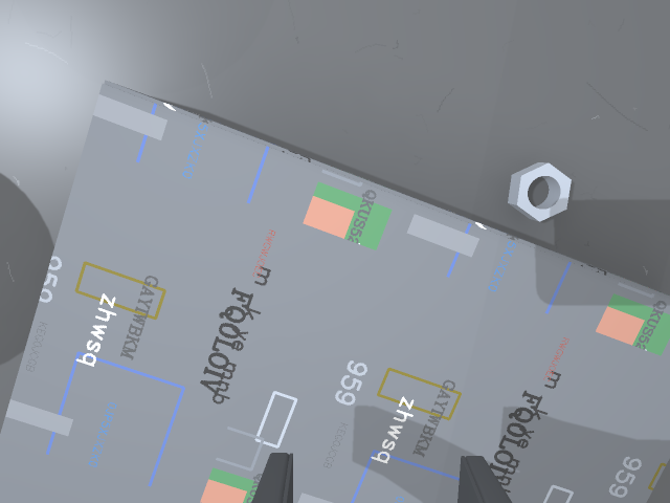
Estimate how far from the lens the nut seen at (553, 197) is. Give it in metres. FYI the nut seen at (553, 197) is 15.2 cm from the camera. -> 0.152 m
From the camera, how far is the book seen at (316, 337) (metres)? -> approximately 0.129 m
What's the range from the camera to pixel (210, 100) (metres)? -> approximately 0.148 m
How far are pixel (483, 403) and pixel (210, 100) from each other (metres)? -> approximately 0.111 m
